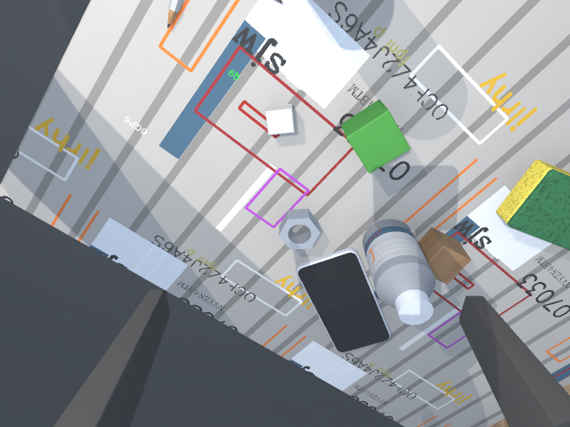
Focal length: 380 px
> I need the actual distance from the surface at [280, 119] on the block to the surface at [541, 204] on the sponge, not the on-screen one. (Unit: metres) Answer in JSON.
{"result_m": 0.266}
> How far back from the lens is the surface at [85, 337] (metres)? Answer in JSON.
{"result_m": 1.63}
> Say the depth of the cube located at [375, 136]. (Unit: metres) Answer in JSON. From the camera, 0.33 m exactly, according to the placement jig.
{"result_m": 0.33}
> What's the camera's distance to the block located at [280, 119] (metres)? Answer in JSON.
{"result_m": 0.347}
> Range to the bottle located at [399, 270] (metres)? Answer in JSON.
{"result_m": 0.348}
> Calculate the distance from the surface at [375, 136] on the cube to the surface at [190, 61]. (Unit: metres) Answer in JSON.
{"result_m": 0.178}
